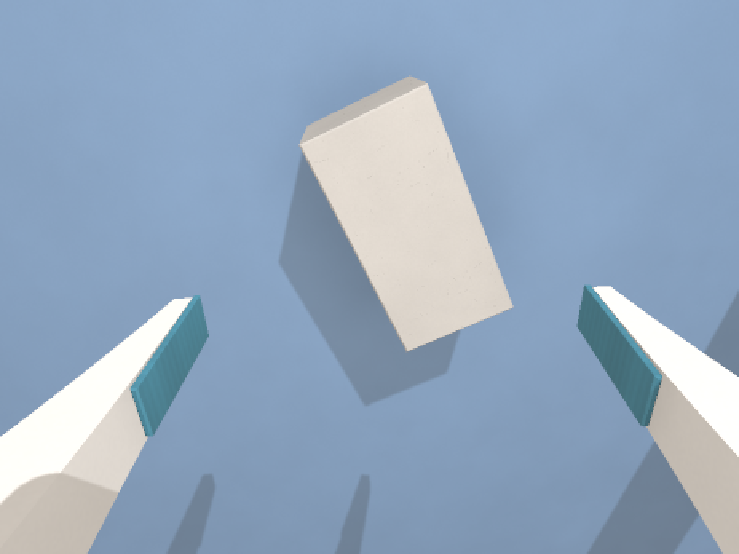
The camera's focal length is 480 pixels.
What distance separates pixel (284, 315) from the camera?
Its depth is about 255 millimeters.
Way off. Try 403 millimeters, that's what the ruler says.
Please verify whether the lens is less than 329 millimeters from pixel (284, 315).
No
